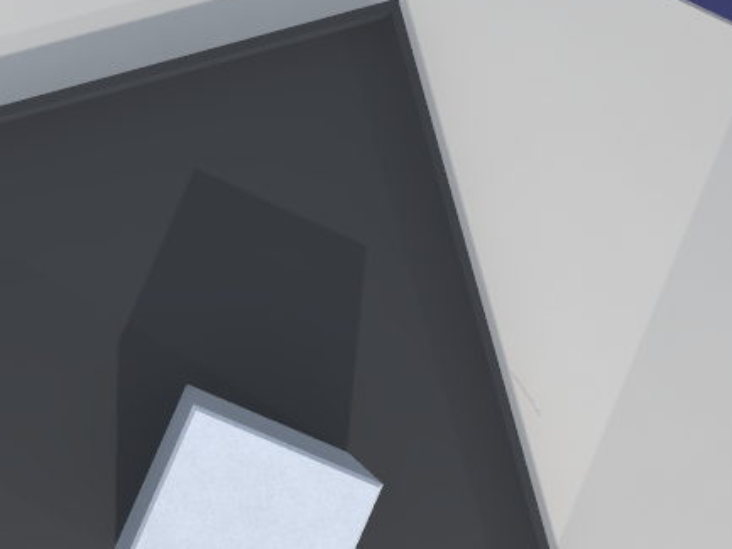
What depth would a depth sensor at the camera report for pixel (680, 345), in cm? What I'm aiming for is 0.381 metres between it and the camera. Roughly 32.5 centimetres from the viewpoint.
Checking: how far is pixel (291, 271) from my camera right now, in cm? Somewhere near 29.9 centimetres.
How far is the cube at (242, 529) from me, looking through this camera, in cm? It's 24.8 centimetres away.
